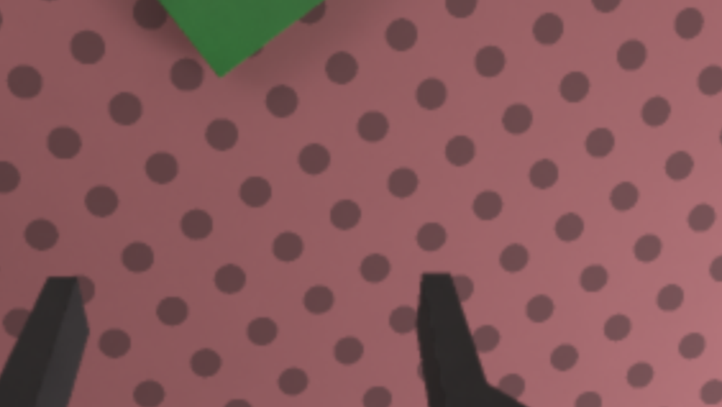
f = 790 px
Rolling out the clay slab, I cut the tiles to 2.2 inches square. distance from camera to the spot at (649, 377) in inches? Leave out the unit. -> 17.1
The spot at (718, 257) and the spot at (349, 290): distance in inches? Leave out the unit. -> 7.6
